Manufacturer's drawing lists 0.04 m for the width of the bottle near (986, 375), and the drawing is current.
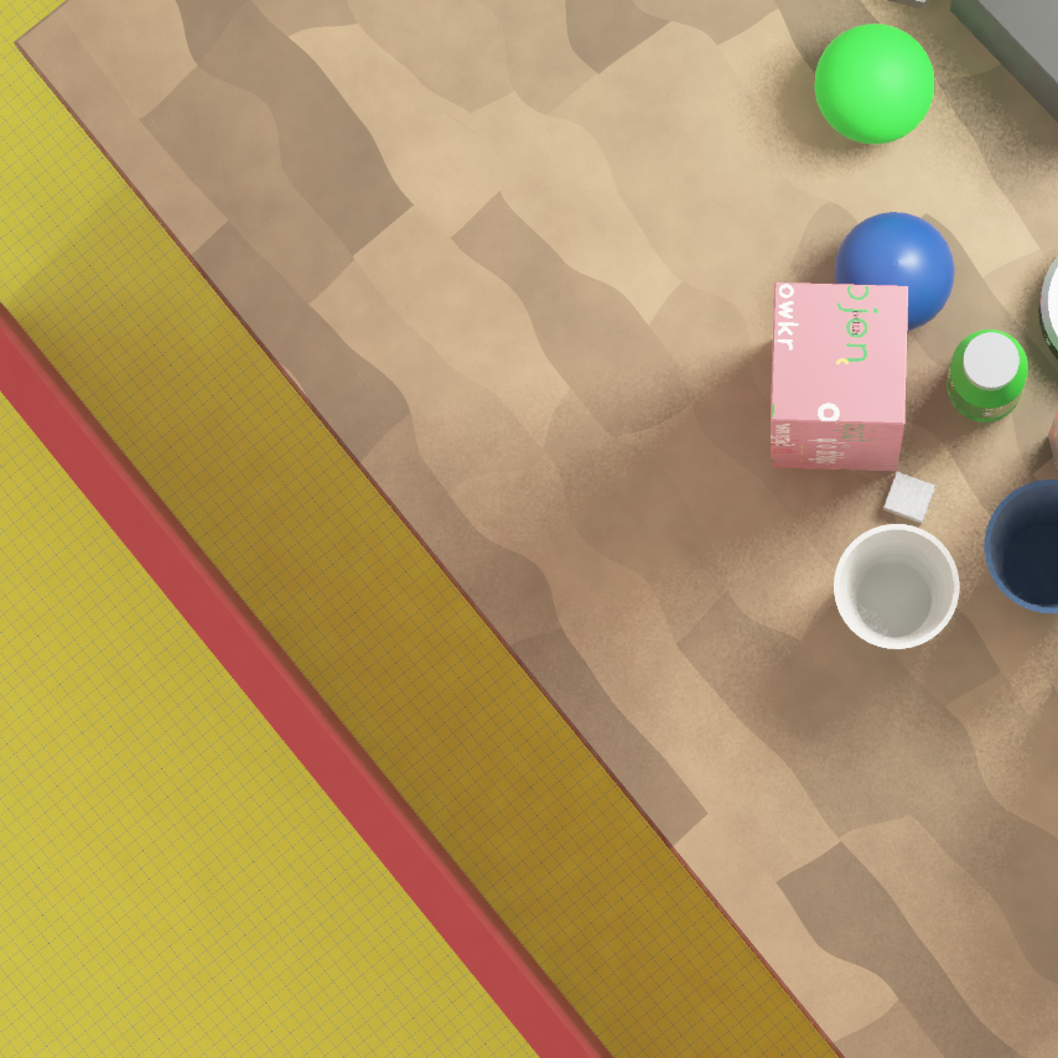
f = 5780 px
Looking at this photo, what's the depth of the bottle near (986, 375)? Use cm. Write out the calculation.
True size ≈ 4.0 cm, as given
Opposite edges: (951, 366), (1024, 384)
Size in pixels = sqrt((1024 - 951)^2 + (384 - 366)^2) = 75 px
Depth = focal length * true size / size in pixels = 5780 * 4.0 / 75 = 308.3 cm
